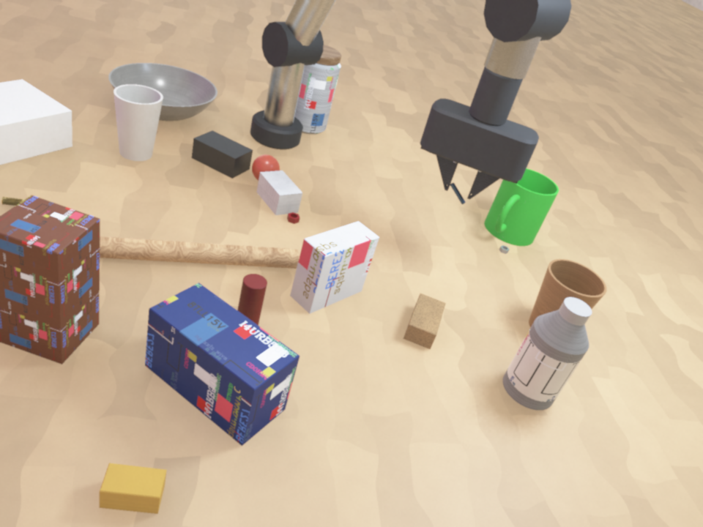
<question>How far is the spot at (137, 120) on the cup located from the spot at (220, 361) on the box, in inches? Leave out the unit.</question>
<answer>18.7</answer>
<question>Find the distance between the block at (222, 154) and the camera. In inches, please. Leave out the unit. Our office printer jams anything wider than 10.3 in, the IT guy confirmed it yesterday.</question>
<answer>36.1</answer>
